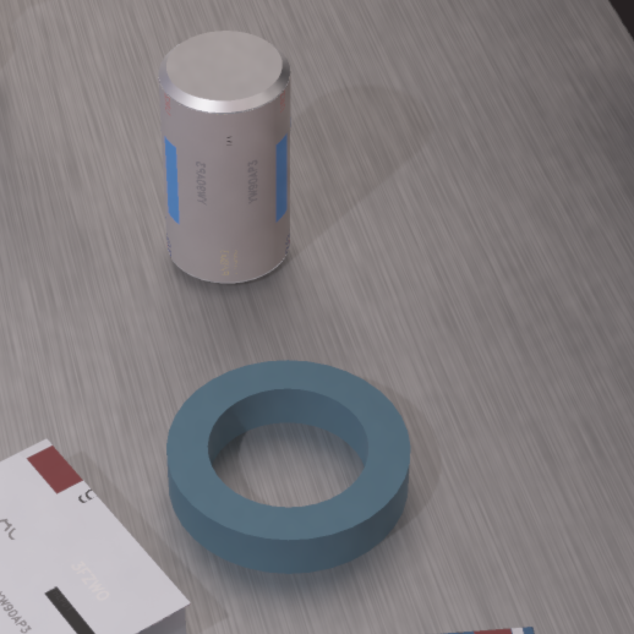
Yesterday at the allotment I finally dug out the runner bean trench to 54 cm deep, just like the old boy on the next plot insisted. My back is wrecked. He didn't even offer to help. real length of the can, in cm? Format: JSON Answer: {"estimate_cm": 13.3}
